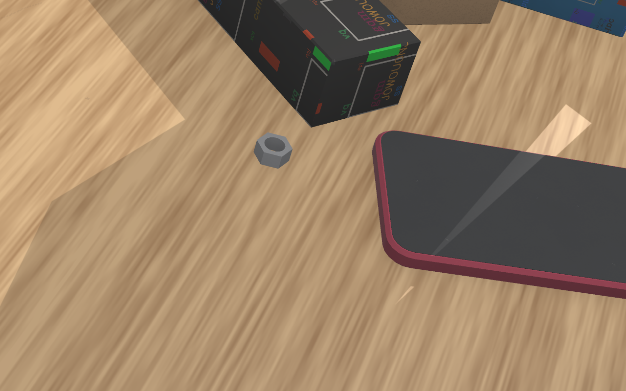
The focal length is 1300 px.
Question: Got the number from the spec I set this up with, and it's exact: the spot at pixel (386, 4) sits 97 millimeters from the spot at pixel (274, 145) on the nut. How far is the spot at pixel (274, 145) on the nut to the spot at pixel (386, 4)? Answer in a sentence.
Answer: The straight-line distance between the spot at pixel (274, 145) on the nut and the spot at pixel (386, 4) is 97 millimeters.

